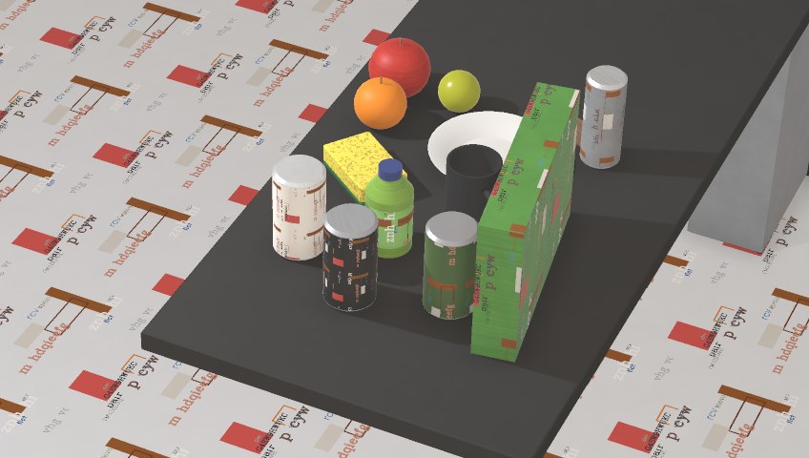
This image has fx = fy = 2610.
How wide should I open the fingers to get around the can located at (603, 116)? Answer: 0.05 m
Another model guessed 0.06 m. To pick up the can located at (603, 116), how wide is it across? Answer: 0.05 m
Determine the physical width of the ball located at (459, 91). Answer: 0.05 m
